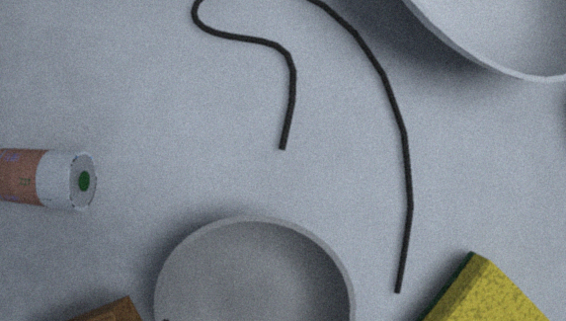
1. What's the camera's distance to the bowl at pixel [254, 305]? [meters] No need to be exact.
I'd say 0.19m.
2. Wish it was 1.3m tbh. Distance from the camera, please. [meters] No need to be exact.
0.19m.
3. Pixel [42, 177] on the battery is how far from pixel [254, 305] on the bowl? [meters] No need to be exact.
They're about 0.13m apart.
